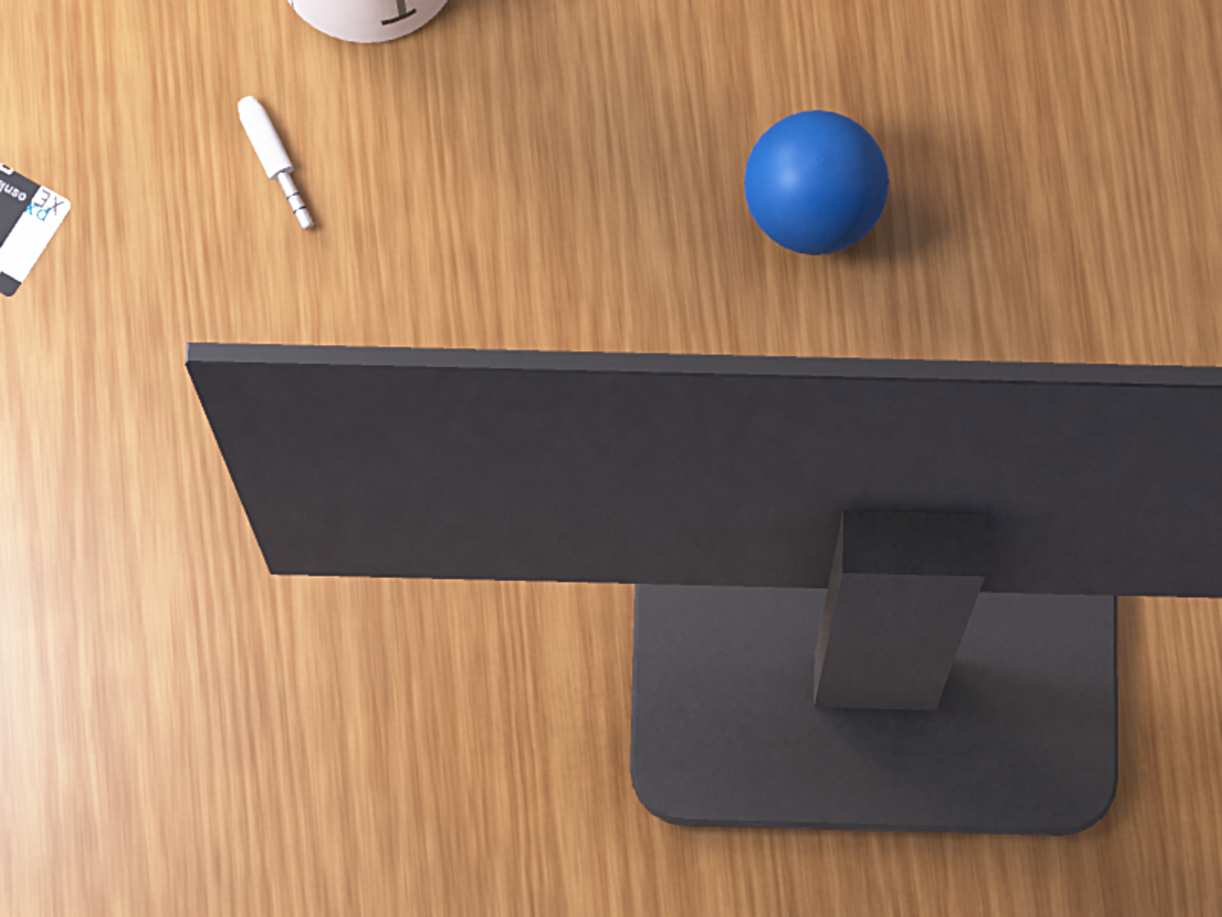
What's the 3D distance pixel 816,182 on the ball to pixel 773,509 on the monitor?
1 foot.

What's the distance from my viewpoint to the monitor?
5.1 feet.

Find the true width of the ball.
0.2 feet.

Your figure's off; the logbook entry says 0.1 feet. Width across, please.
0.1 feet.

